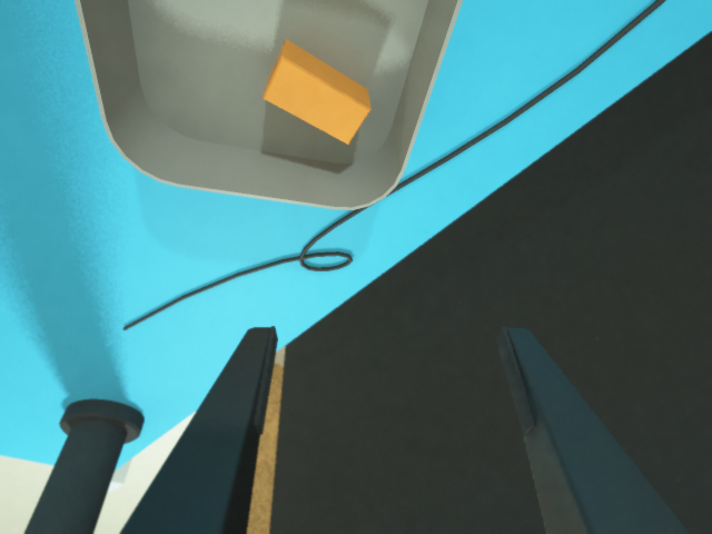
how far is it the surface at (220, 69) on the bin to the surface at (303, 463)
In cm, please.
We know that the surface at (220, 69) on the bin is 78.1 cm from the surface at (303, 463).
From what you told me, 78.1 cm.
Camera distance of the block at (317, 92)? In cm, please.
It's 21 cm away.
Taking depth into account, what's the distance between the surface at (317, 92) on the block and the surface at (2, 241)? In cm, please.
Straight line: 27.7 cm.
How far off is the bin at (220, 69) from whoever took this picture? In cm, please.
The camera is 22.7 cm from the bin at (220, 69).
